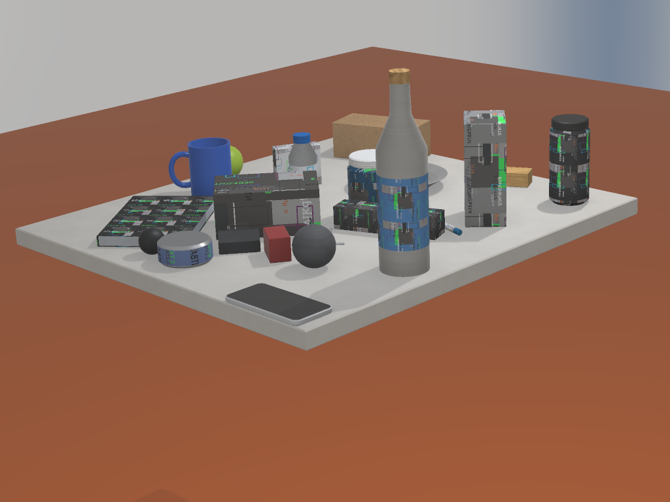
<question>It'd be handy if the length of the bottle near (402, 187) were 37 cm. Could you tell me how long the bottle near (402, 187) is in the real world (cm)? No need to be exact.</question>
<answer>31 cm</answer>
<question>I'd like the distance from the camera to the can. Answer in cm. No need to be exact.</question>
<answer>219 cm</answer>
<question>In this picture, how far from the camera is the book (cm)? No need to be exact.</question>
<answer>239 cm</answer>
